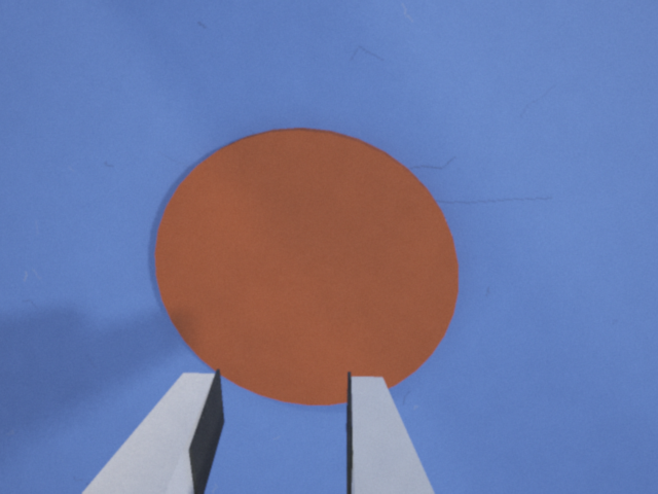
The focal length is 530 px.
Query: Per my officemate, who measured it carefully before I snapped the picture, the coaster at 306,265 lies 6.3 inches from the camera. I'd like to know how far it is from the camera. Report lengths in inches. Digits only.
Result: 6.3
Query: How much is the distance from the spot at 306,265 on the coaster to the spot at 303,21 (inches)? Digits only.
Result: 2.6
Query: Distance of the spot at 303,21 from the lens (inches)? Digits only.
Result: 5.4
